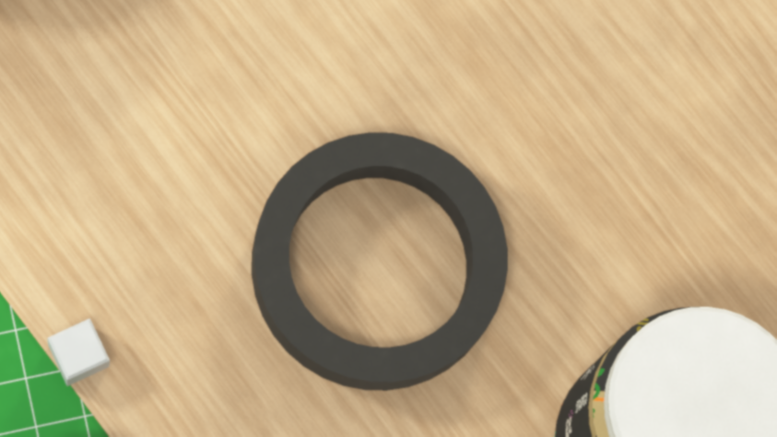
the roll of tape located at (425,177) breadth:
0.1 m.
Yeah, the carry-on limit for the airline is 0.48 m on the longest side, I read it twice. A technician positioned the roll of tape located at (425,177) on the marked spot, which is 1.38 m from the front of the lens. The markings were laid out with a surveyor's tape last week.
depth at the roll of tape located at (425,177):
1.38 m.
